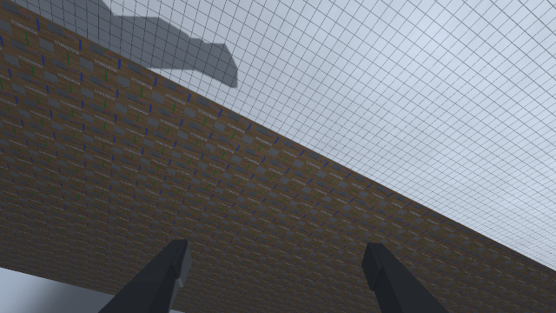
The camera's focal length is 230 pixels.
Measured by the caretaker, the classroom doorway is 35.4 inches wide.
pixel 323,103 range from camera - 10.2 inches.
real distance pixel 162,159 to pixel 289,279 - 75.2 inches.
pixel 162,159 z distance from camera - 59.7 inches.
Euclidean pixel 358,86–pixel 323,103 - 1.6 inches.
